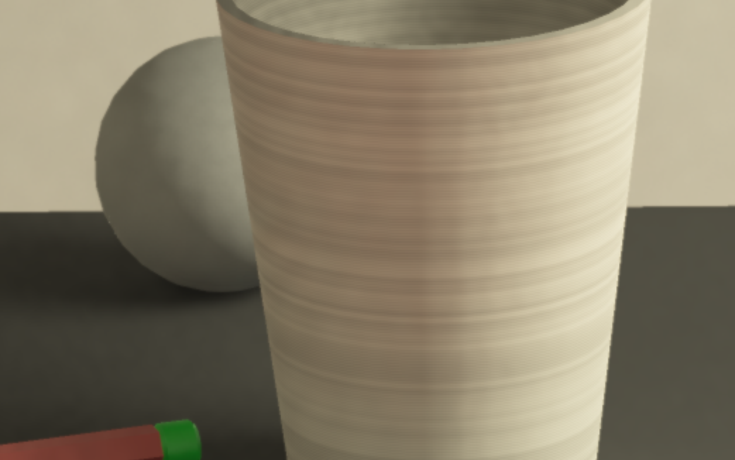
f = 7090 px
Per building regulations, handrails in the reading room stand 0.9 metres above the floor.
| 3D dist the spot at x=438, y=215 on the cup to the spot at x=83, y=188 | 0.8 metres |
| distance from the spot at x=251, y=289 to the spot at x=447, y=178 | 0.2 metres |
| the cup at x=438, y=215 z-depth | 1.4 metres |
